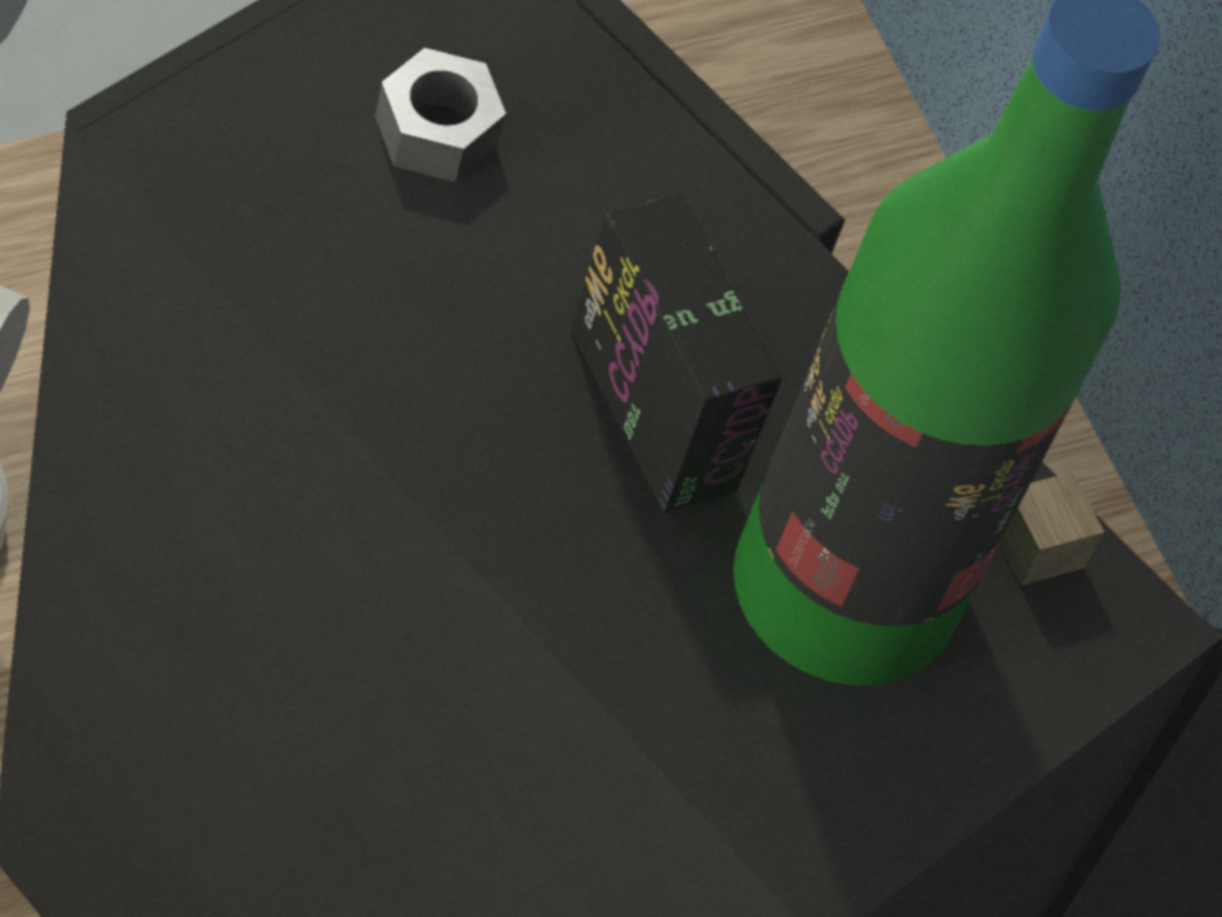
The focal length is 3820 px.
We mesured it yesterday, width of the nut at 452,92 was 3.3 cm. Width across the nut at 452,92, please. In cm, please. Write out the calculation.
True span = 3.3 cm (as stated)
Answer: 3.3 cm
